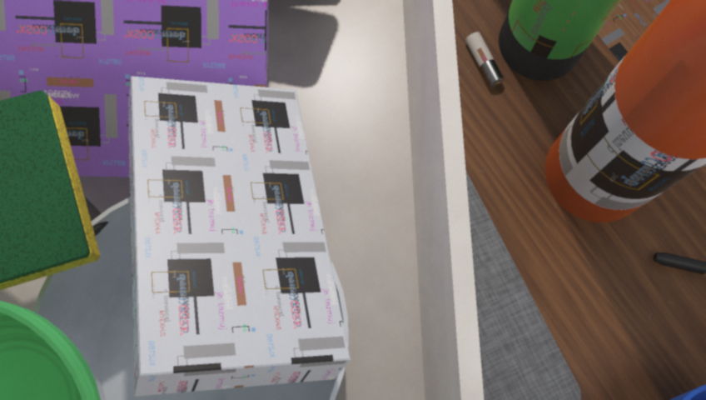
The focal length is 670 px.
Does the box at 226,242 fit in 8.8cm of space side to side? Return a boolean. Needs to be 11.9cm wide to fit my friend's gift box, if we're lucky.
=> false
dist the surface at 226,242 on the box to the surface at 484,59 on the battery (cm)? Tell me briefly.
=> About 32.2cm, straight-line.
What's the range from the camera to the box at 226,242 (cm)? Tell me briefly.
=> About 37.9cm from the camera.
